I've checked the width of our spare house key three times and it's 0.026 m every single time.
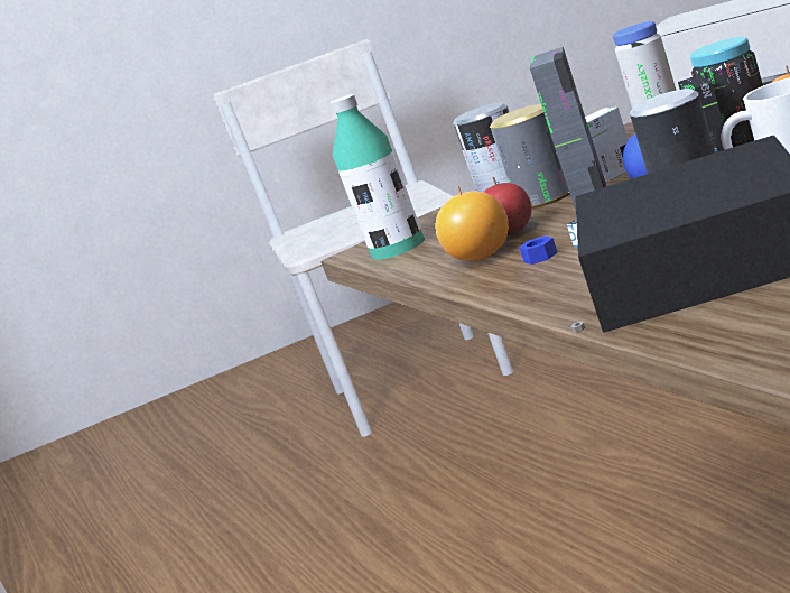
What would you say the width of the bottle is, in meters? 0.07 m
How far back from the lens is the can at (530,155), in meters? 1.5 m
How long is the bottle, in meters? 0.2 m
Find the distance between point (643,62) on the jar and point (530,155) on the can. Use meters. 0.24 m
